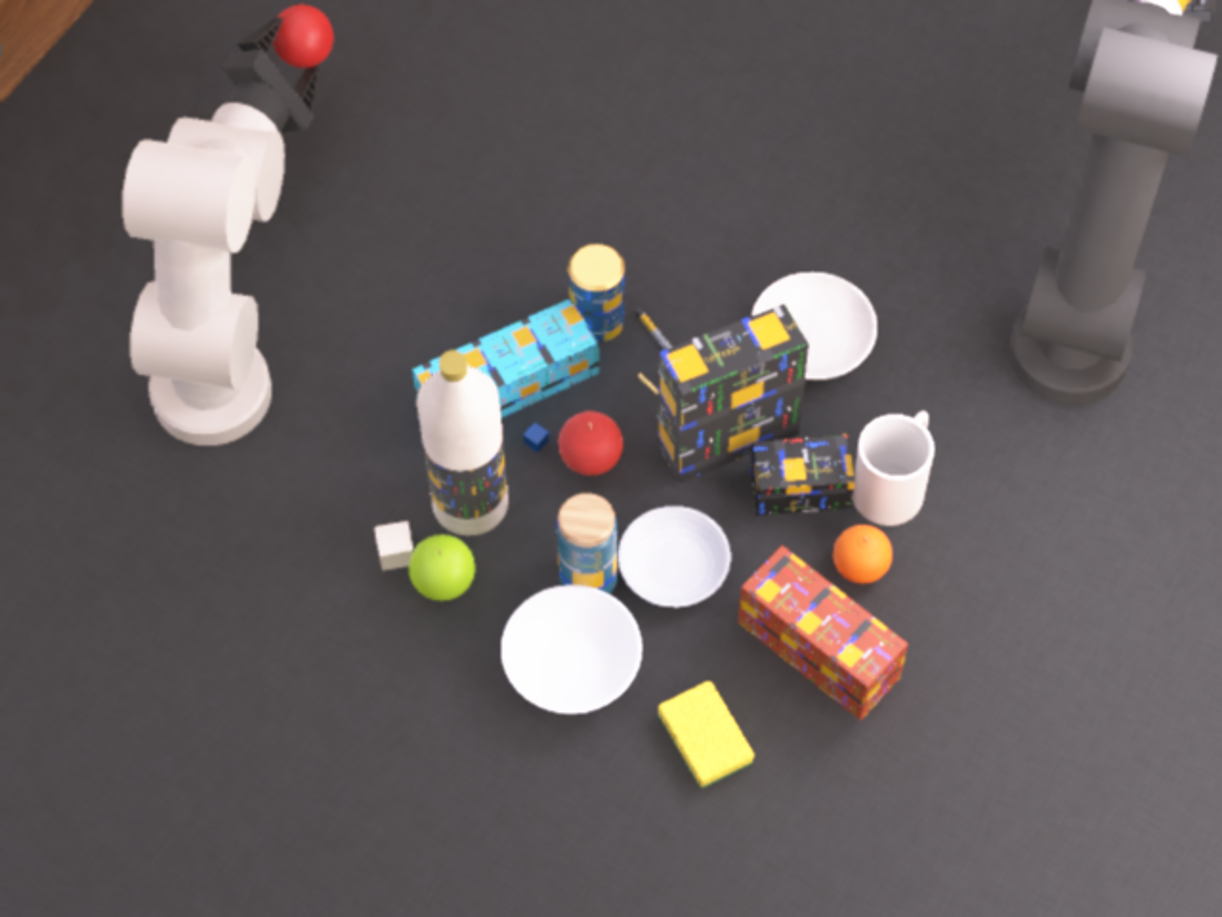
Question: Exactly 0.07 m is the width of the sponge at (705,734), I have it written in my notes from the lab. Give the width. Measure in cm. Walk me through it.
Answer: Real size = 7.0 cm (your figure)
Answer: 7.0 cm
